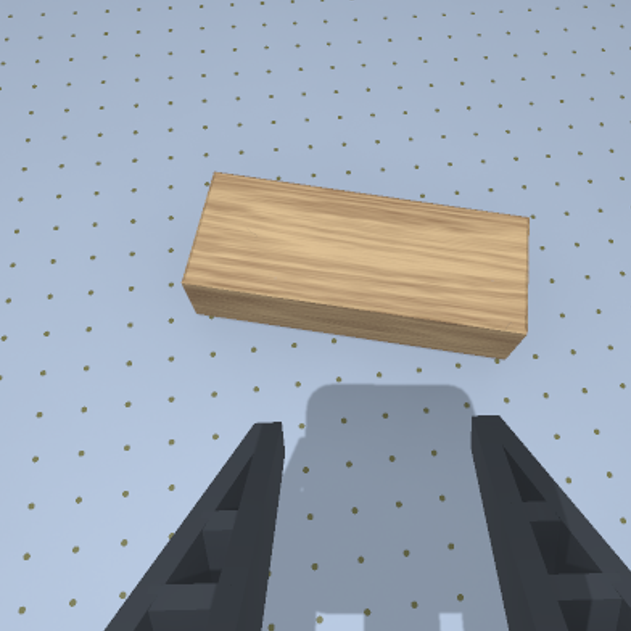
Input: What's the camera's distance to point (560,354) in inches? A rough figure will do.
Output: 7 in.
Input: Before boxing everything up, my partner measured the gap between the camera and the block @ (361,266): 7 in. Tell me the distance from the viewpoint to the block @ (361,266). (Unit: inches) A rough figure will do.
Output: 7 in.
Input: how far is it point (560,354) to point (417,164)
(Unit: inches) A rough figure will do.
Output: 3 in.
